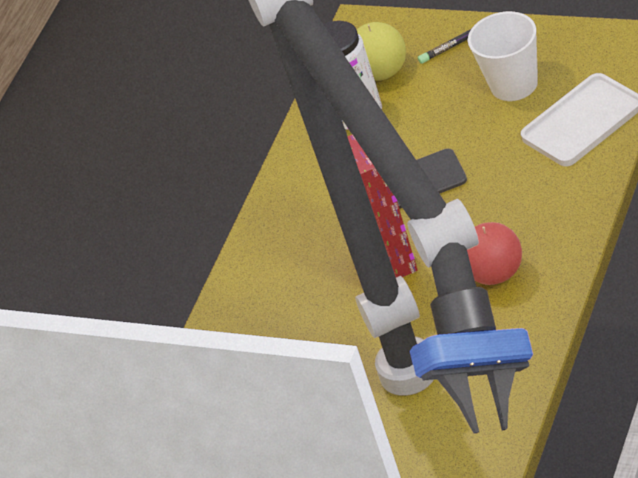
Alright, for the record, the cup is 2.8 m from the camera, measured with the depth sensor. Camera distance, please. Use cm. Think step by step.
Distance ≈ 280.0 cm (from the question)
So the depth is 280.0 cm.
